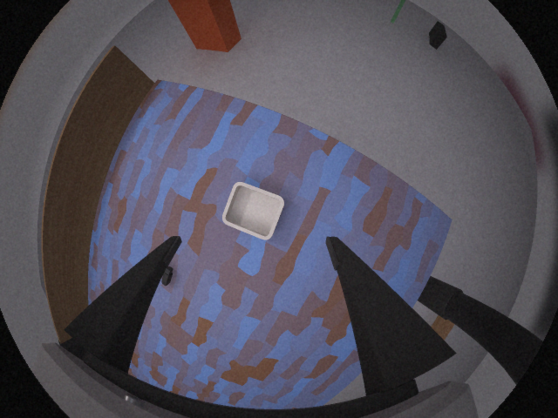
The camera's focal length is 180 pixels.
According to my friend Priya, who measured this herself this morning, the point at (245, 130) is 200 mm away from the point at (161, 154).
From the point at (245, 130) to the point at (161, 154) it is 200 mm.
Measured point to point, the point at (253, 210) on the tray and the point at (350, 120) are 1151 mm apart.
